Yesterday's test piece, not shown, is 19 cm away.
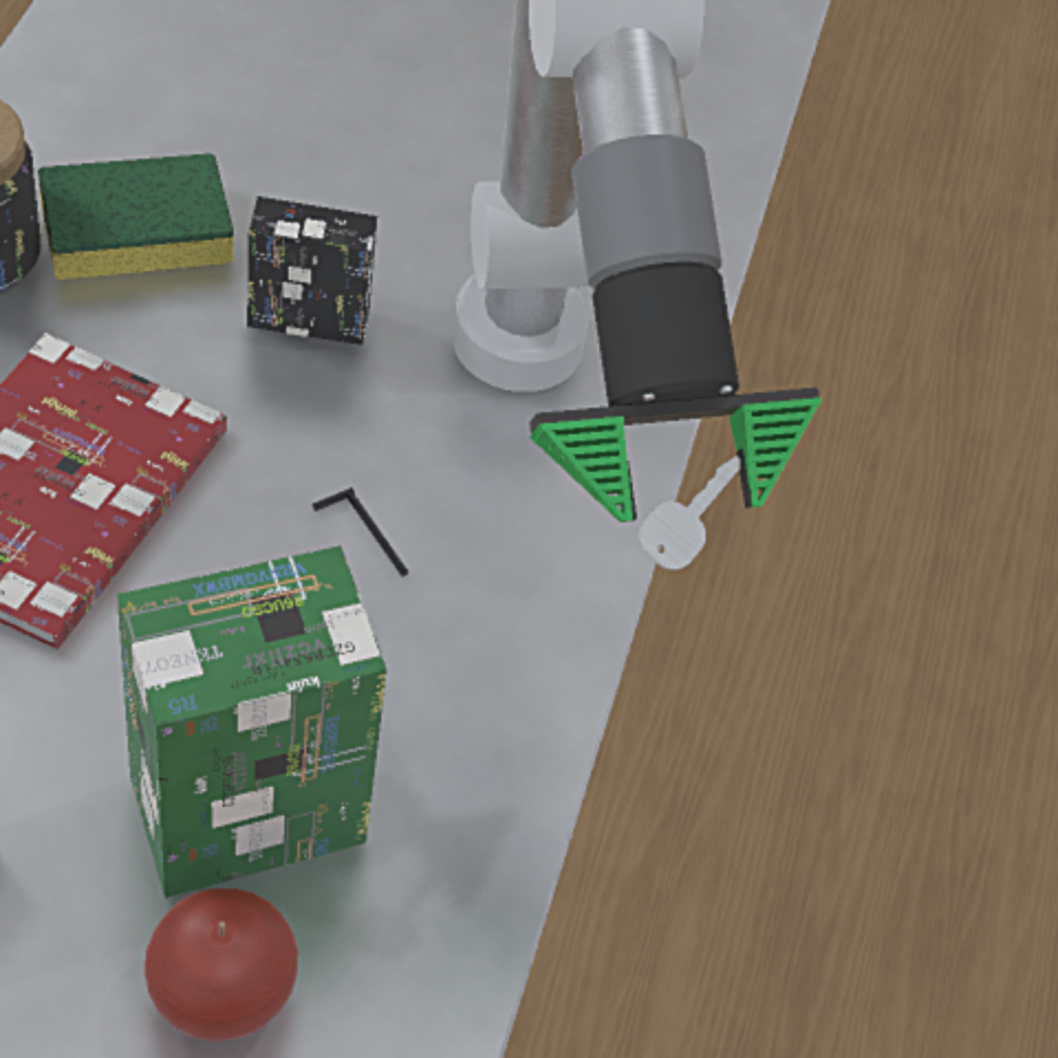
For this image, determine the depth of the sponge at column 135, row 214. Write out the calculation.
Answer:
Physical size: about 10.4 cm
Edge pixels: (45, 224), (225, 206)
Apparent size = sqrt((225 - 45)^2 + (224 - 206)^2) = 181 px
Focal length: about 2030 px
Distance = focal length * physical size / apparent size = 2030 * 10.4 / 181 = 116.6 cm
